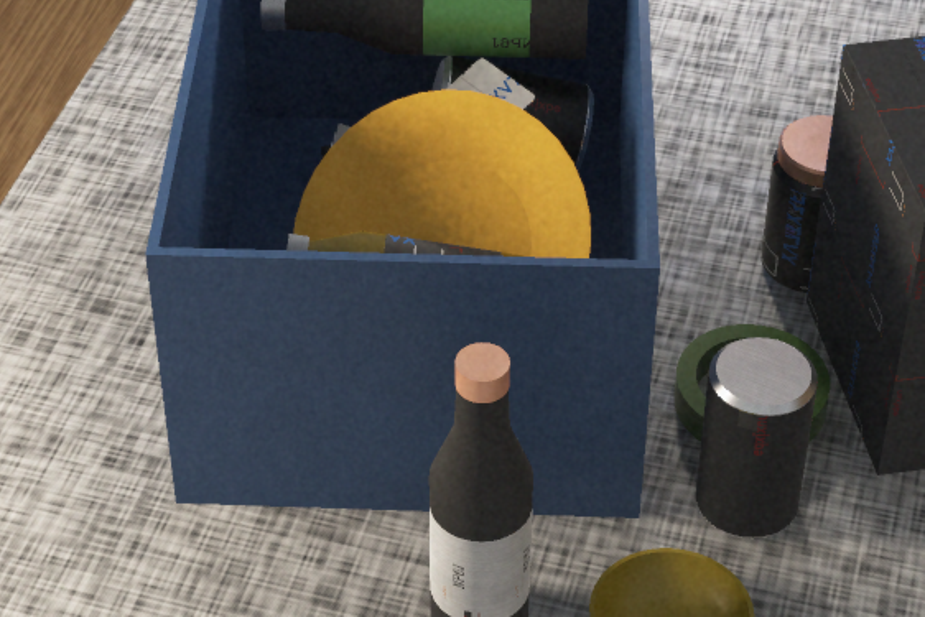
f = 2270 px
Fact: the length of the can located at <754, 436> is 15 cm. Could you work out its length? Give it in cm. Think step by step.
Physical size = 15.0 cm, as given
There's nothing to calculate: the length is 15.0 cm.
